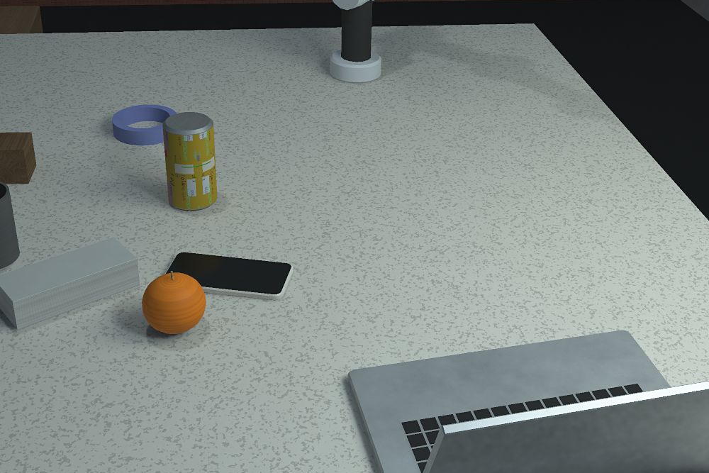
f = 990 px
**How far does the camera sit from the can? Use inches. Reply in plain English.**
Roughly 51.3 in.

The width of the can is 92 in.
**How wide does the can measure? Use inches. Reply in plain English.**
About 2.6 in, going by the photo. Is 92 in a typo?

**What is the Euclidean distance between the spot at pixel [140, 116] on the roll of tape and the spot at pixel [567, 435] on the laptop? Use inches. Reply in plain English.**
Roughly 40.5 in in a straight line.

